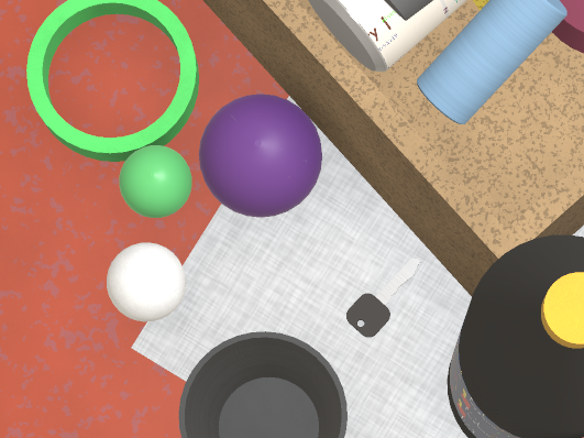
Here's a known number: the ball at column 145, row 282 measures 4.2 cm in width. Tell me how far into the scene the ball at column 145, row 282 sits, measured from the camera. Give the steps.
Real span ≈ 4.2 cm (as stated)
Opposite edges: (107, 281), (185, 281)
Apparent span = 185 − 107 = 78 px
Focal length ≈ 2320 px
Depth = focal length × real span ÷ apparent span = 2320 × 4.2 ÷ 78 = 124.9 cm
